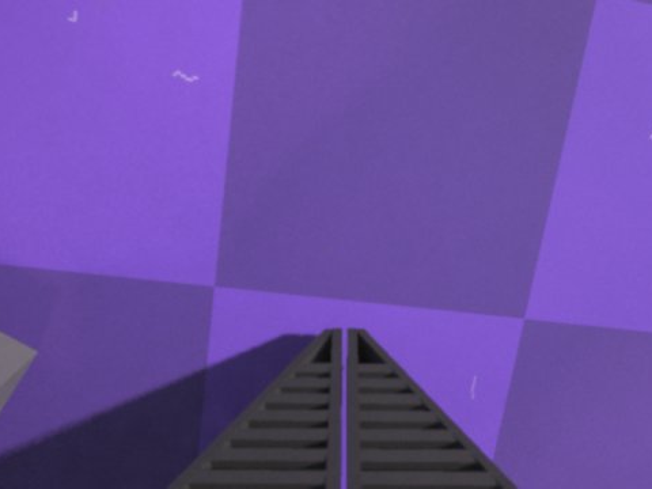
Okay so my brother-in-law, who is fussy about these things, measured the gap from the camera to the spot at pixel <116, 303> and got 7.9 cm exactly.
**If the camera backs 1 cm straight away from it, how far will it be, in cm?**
It works out to 8.9 cm.

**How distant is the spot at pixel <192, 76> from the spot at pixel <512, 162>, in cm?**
It comes to 4.8 cm.

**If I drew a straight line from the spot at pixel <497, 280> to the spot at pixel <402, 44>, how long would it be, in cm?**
It comes to 3.9 cm.

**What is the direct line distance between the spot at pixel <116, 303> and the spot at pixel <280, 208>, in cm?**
I get 2.8 cm.

